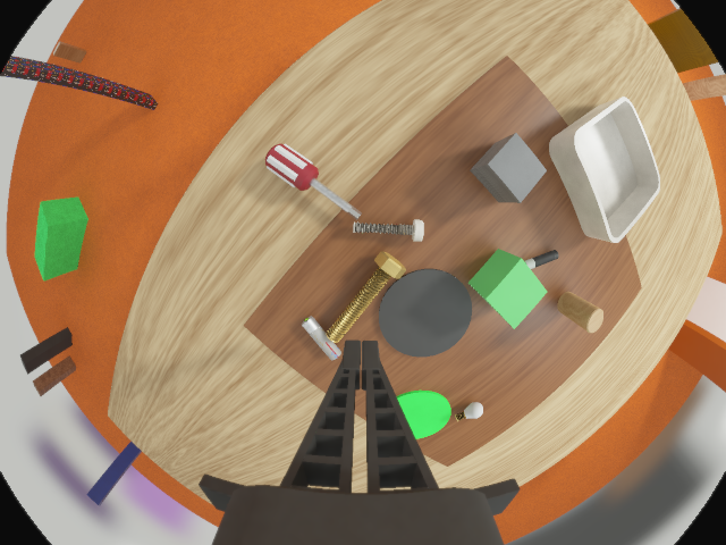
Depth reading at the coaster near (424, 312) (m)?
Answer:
0.246 m.
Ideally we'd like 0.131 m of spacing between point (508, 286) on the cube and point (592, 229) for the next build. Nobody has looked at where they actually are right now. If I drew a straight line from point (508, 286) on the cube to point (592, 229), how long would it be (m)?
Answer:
0.139 m.
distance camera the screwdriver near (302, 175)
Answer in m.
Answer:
0.198 m.
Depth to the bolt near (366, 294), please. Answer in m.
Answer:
0.229 m.
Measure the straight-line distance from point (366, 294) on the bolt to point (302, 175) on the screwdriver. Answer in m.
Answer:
0.117 m.
